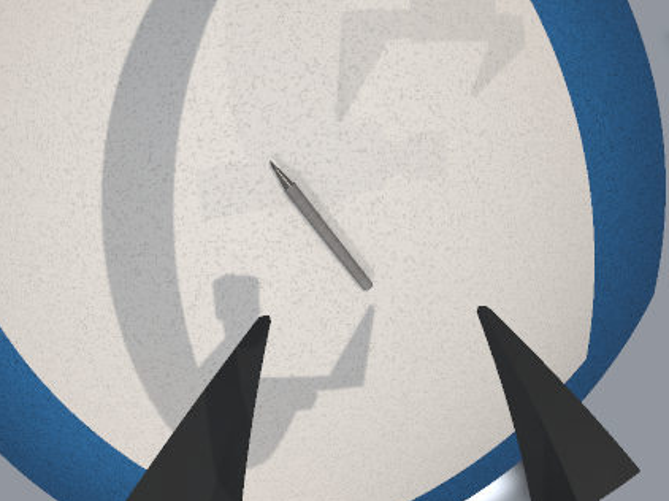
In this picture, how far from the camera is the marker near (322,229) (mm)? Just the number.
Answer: 238
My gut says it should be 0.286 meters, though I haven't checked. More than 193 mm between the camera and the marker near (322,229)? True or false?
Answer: true
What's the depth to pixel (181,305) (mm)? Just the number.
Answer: 240
